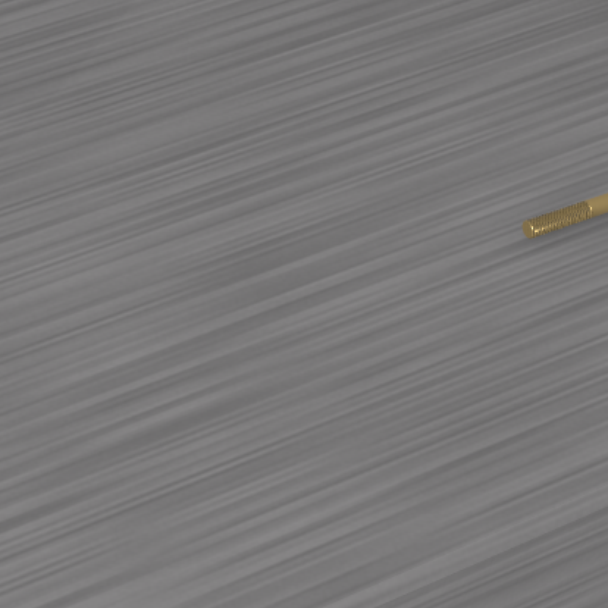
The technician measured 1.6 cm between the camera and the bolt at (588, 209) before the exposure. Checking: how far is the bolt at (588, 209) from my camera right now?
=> It looks closer to 52 cm, so I'd double-check that 1.6 cm.
